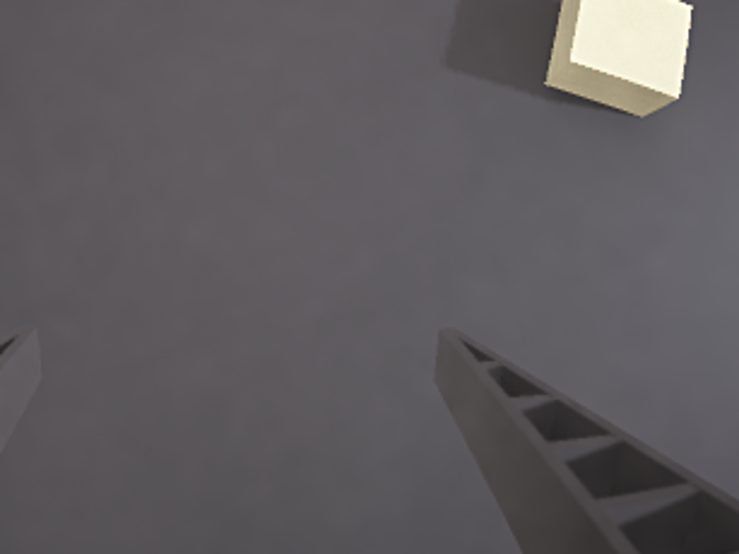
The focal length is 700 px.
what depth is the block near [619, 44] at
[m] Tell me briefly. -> 0.225 meters, roughly.
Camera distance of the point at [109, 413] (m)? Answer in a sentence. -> The depth is 0.263 meters.
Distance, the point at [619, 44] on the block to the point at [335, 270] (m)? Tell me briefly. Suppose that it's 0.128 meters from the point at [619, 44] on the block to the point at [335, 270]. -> 0.128 meters
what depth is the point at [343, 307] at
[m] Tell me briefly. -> 0.256 meters from the camera.
